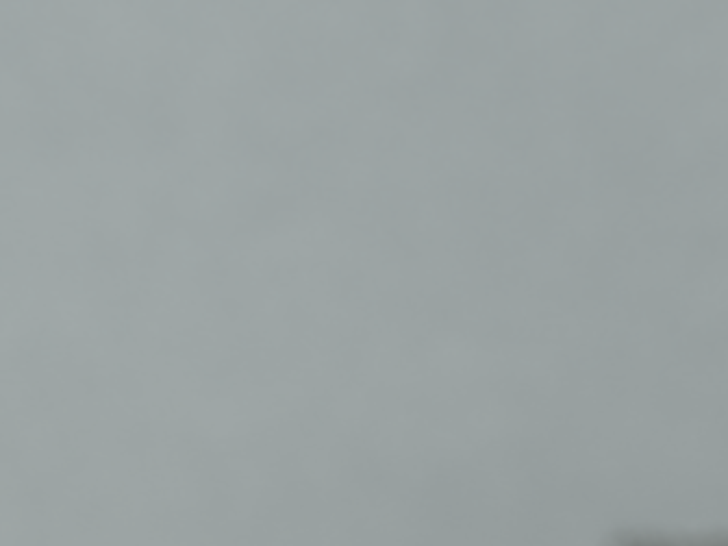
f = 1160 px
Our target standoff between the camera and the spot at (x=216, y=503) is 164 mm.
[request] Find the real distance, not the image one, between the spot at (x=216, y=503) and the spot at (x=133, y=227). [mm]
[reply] 35 mm
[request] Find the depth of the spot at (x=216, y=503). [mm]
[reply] 130 mm
